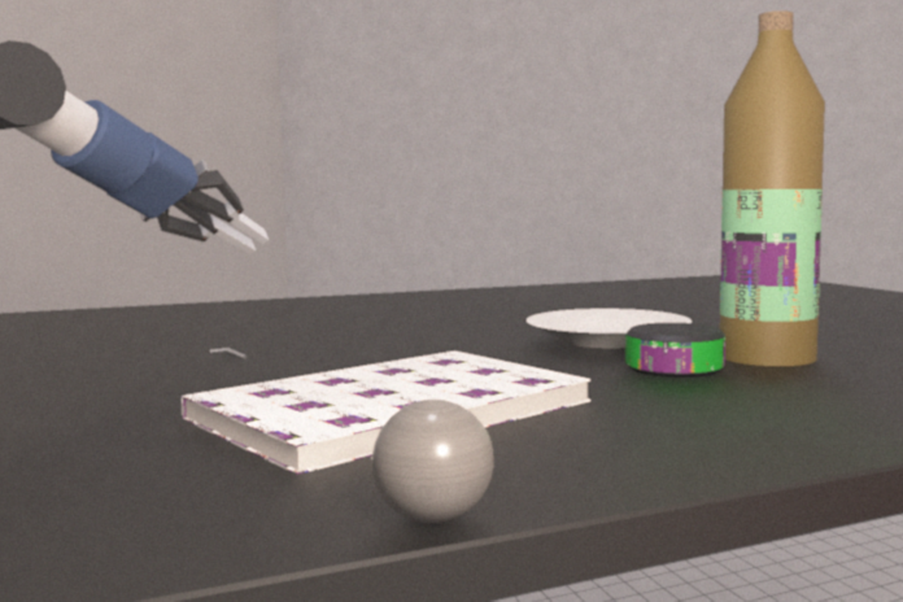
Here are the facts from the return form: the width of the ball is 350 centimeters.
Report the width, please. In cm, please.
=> About 5.4 centimeters, going by the photo. Is 350 centimeters a typo?
